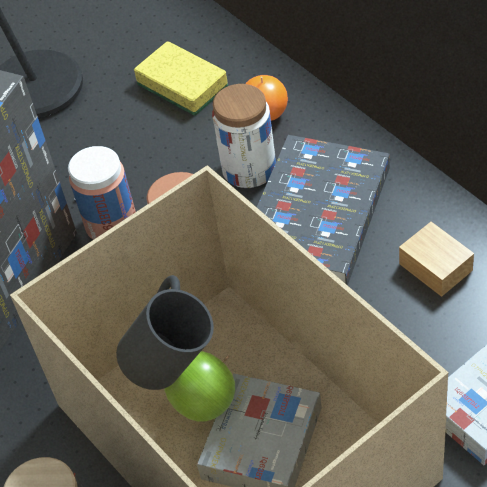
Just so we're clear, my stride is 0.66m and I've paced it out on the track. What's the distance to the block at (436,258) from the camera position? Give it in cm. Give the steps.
Real size ≈ 8.3 cm
Endpoints: (410, 238), (462, 278)
Apparent size = √((462 - 410)² + (278 - 238)²) = 66 px
Focal length ≈ 1200 px
Depth = focal length × real size / apparent size = 1200 × 8.3 / 66 = 150.9 cm
